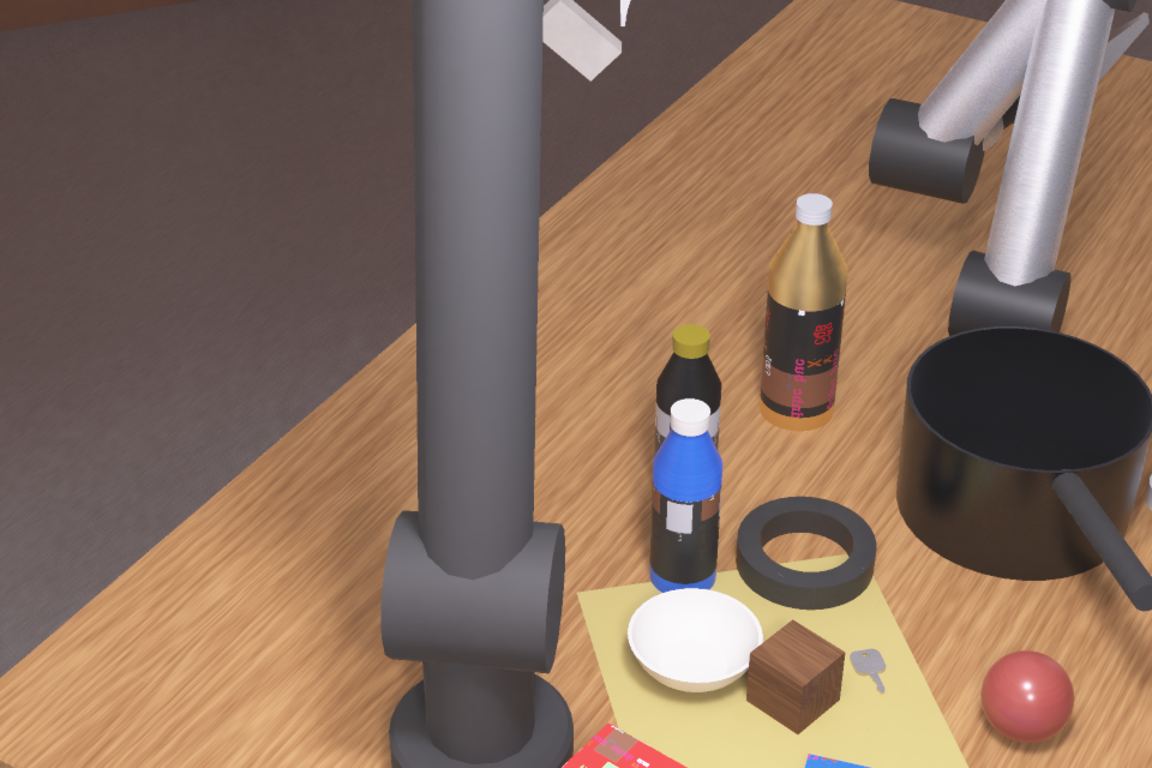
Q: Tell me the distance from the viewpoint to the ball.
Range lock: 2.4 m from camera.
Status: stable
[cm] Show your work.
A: Distance ≈ 240.0 cm, as given
There's nothing to calculate: the depth is 240.0 cm.
